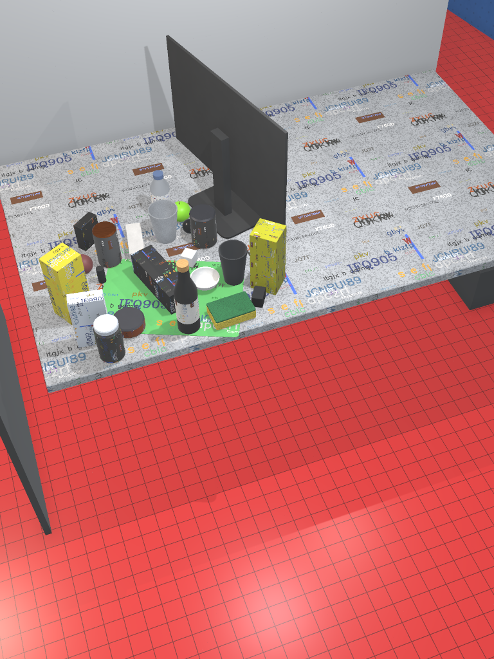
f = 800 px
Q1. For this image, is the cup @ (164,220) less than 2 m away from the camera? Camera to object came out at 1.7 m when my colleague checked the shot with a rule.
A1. yes

